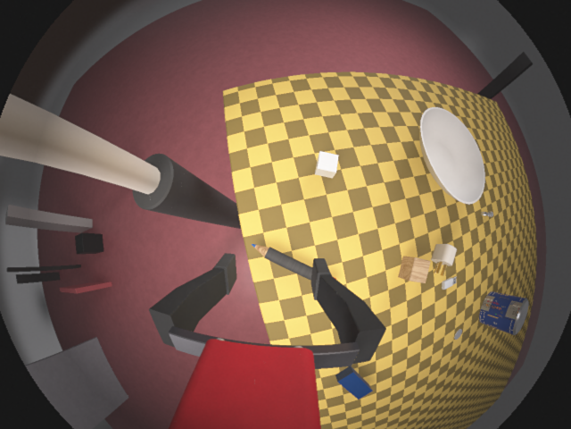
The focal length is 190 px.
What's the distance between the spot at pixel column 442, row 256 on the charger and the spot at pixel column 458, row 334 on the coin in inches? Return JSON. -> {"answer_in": 8.4}
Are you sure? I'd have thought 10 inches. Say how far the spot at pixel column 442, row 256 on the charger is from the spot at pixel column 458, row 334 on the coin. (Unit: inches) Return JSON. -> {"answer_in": 8.4}
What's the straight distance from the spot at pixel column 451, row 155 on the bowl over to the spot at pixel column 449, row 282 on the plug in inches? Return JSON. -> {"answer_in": 9}
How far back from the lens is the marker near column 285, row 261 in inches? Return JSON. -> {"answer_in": 8.5}
